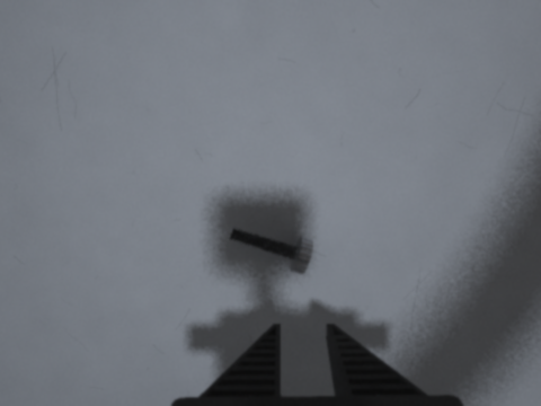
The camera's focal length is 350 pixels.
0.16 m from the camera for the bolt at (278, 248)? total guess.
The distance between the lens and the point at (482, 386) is 0.213 m.
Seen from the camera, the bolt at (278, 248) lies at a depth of 0.179 m.
